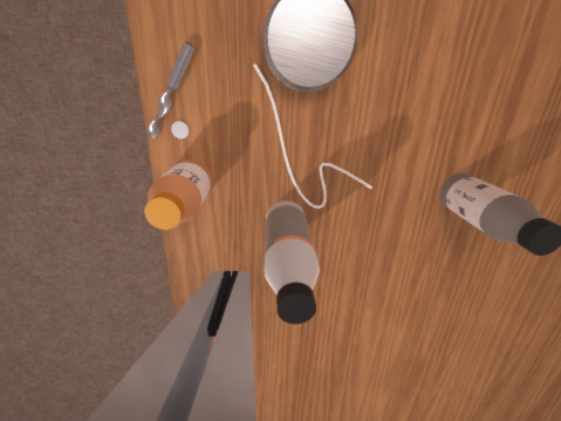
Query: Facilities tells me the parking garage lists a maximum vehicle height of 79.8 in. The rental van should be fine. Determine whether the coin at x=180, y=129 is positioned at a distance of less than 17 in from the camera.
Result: Yes
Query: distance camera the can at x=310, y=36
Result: 9.8 in
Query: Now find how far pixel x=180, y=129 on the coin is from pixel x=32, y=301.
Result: 63.8 in
